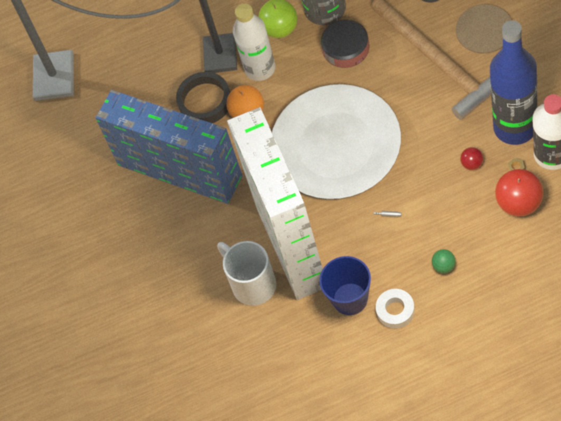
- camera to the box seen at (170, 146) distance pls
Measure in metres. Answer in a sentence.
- The box seen at (170, 146) sits about 2.73m away.
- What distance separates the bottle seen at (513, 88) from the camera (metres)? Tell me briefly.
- Looks like 2.65m.
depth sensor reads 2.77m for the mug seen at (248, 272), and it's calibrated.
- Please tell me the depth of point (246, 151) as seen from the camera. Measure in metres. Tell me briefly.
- Depth: 2.53m.
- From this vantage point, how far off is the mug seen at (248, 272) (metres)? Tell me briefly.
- Depth: 2.77m.
